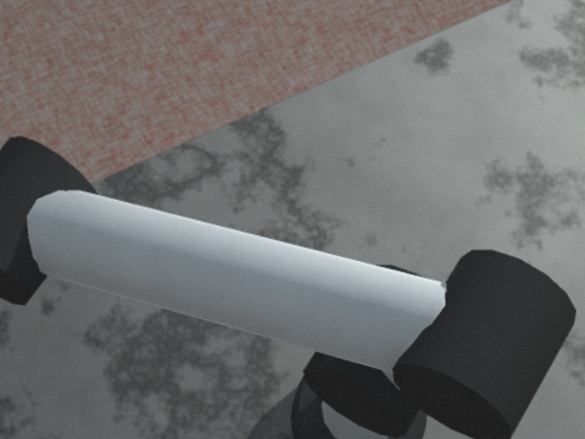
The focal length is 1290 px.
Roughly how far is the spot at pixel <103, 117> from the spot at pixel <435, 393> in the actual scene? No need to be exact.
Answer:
147 centimetres
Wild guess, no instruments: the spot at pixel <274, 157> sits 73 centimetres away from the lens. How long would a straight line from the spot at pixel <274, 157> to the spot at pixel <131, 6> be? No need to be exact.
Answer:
120 centimetres
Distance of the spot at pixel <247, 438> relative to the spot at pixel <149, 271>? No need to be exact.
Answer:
24 centimetres
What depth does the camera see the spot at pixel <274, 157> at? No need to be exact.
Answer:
109 centimetres
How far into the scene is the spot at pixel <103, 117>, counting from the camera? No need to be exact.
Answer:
213 centimetres
